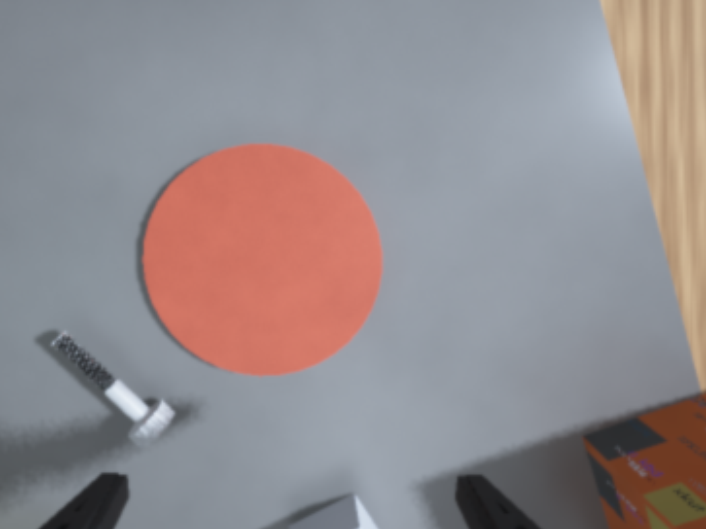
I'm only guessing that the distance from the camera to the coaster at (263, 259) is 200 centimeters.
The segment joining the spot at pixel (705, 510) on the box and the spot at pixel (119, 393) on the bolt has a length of 22.1 centimeters.
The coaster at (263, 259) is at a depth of 17.3 centimeters.
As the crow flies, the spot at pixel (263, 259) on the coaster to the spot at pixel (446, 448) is 12.3 centimeters.
